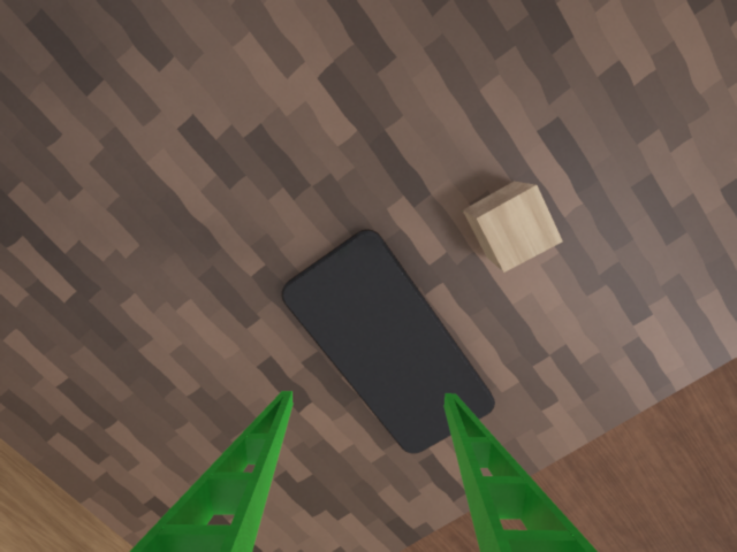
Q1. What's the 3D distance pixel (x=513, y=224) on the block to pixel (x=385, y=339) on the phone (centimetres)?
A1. 9.8 cm

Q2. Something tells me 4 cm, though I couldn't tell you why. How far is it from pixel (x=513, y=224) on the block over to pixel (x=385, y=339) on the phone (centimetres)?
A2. 9.8 cm

